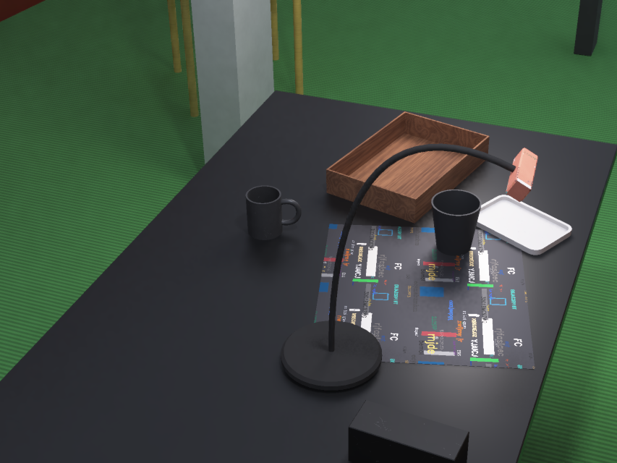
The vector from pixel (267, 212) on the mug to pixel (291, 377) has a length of 0.4 m.
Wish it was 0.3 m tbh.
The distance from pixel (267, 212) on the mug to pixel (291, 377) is 0.4 m.
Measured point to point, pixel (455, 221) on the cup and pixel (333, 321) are 0.4 m apart.
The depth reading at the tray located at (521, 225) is 2 m.
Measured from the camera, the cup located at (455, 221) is 1.9 m away.
